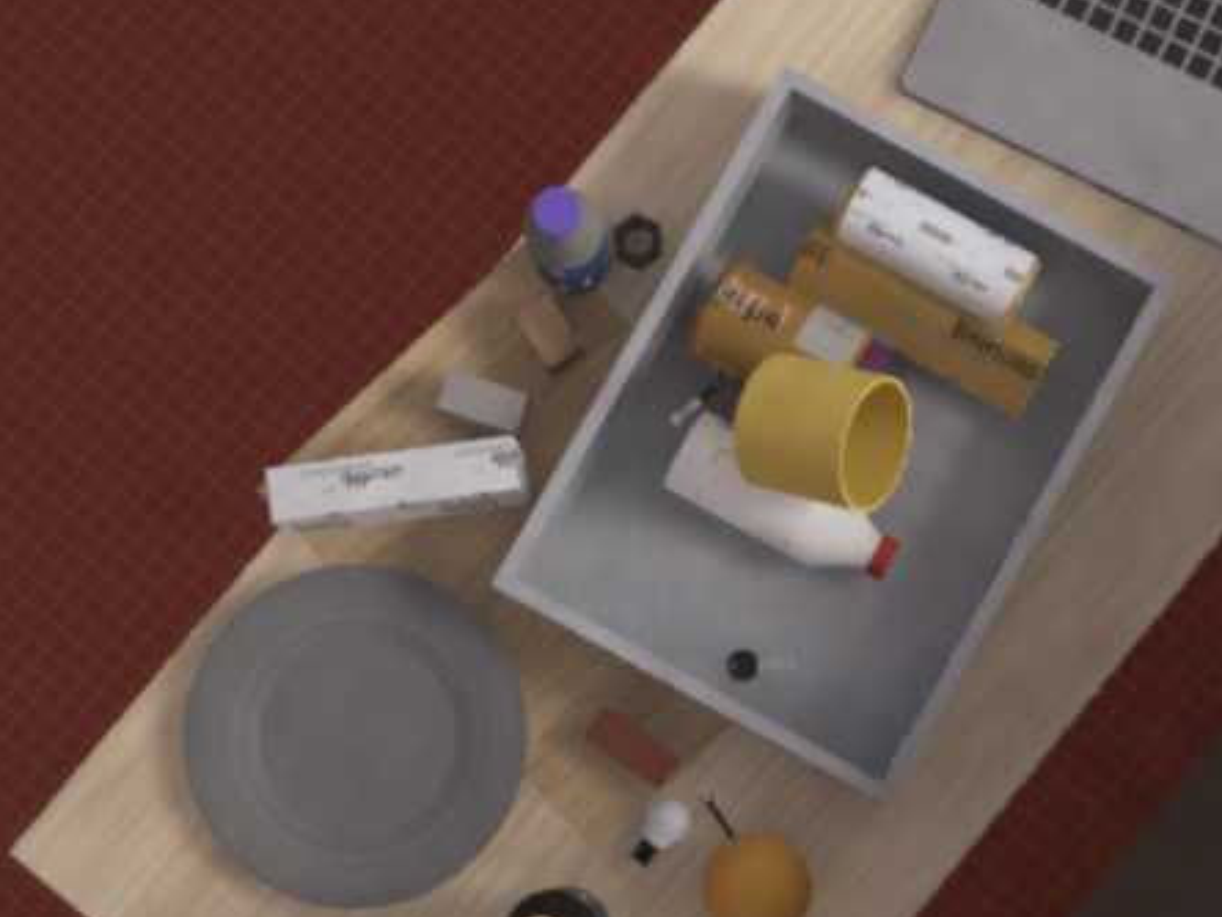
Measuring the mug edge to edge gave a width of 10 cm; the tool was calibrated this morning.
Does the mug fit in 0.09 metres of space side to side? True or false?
False

